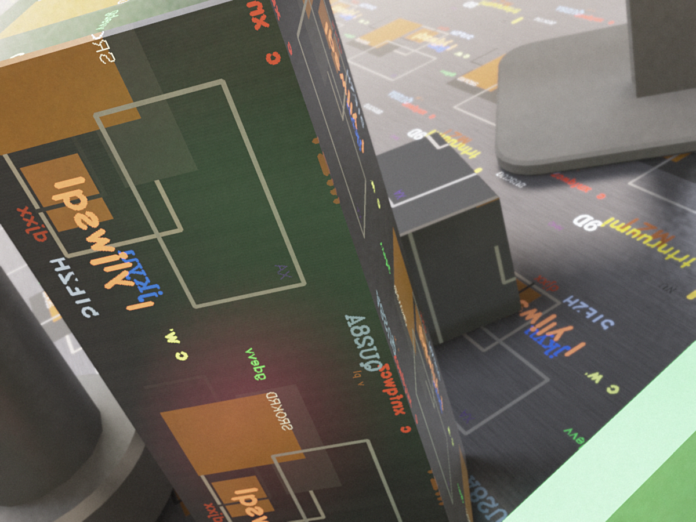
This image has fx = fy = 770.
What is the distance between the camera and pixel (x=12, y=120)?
Roughly 141 mm.
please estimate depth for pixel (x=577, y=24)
Roughly 583 mm.
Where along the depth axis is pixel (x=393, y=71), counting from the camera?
Roughly 611 mm.
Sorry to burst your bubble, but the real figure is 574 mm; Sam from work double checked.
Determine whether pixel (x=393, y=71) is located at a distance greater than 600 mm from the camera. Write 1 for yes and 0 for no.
0
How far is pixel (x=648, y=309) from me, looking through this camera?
Roughly 307 mm.
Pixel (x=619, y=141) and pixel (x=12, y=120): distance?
Roughly 329 mm.
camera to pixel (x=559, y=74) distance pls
Roughly 472 mm.
